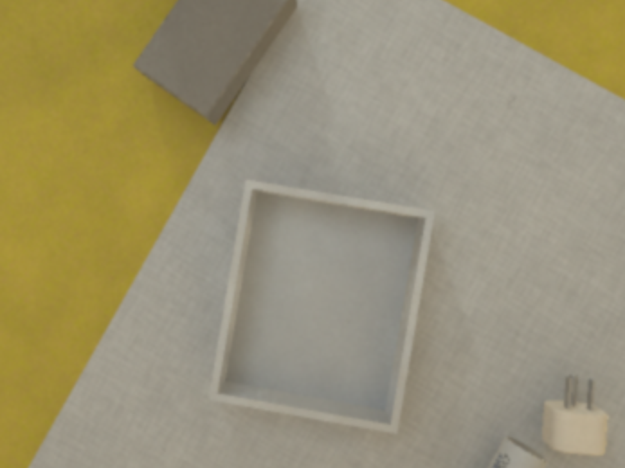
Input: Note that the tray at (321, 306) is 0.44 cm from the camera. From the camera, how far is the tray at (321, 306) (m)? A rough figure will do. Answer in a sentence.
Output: It looks closer to 0.44 meters, so I'd double-check that 0.44 cm.
